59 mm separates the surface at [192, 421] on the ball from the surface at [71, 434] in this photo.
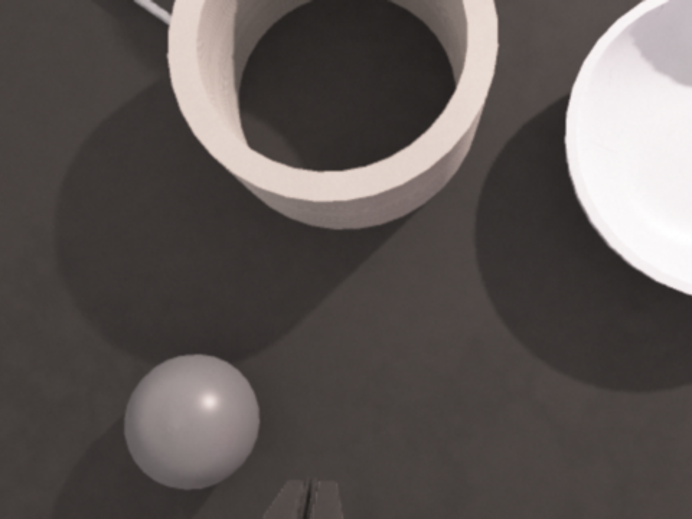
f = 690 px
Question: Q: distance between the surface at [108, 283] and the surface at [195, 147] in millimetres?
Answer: 49 mm

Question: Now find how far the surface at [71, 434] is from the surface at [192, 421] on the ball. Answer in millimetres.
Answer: 59 mm, going by the figure you gave.

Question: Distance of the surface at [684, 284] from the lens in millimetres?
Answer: It's 171 mm away.

